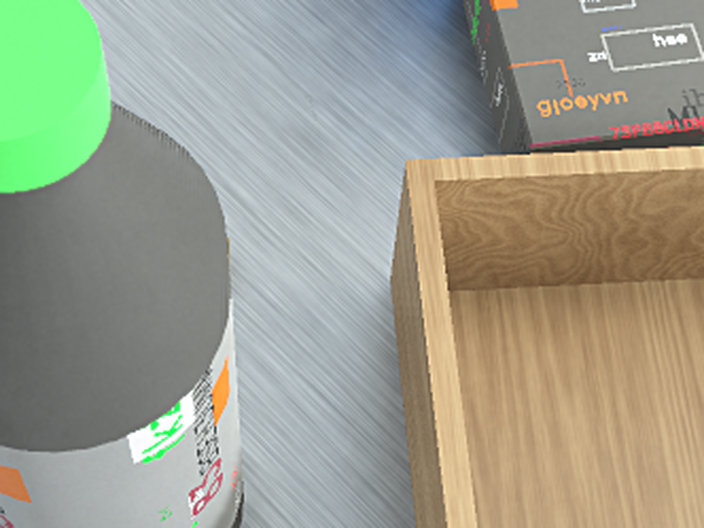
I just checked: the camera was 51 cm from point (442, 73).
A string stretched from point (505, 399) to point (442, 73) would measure 12 cm.
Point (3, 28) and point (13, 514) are 13 cm apart.
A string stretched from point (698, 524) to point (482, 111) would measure 15 cm.
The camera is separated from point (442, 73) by 51 cm.
